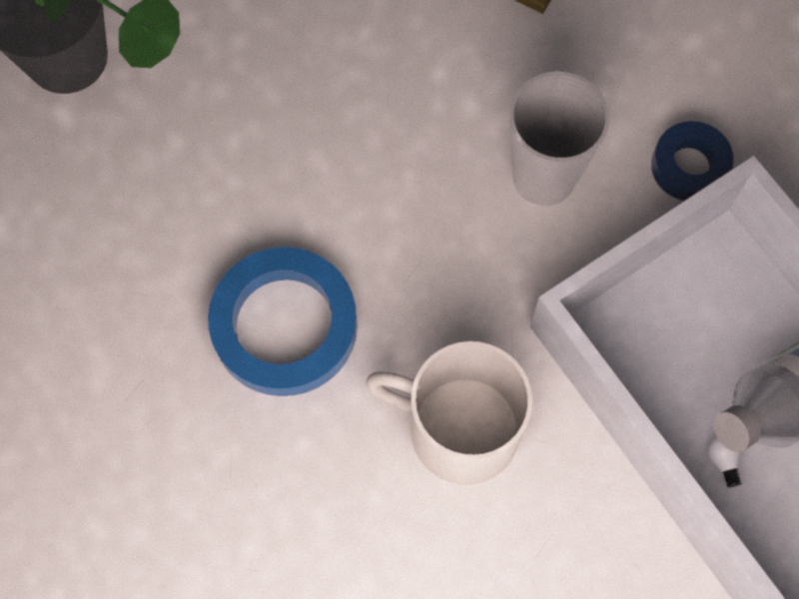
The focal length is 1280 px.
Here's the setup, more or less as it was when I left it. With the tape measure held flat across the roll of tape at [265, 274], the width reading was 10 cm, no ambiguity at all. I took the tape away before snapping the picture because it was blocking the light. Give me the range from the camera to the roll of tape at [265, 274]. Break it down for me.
Actual span = 10.0 cm, as given
Edges: (210, 339), (355, 303)
Span in pixels = √((355 − 210)² + (339 − 303)²) = 149 px
Depth = focal length × actual span ÷ span in pixels = 1280 × 10.0 ÷ 149 = 85.9 cm
